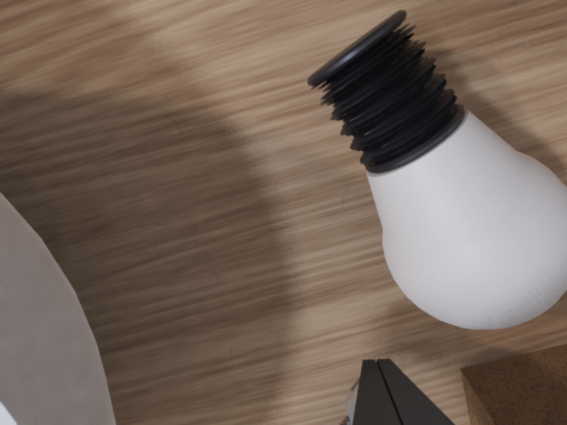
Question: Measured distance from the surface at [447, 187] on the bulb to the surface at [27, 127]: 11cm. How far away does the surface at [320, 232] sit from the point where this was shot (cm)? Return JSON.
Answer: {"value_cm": 13.5}

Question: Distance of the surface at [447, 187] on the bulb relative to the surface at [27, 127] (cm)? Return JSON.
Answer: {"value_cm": 11}

